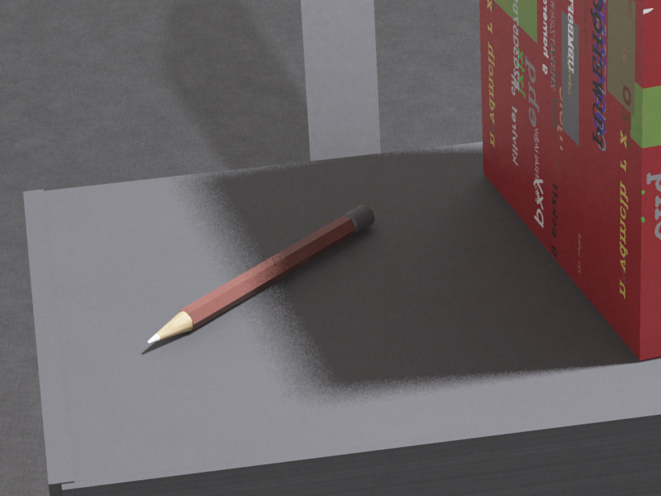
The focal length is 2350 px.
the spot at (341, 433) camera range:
30.5 inches
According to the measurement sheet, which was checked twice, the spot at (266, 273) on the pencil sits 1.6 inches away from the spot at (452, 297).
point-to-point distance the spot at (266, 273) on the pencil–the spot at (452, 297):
1.6 inches
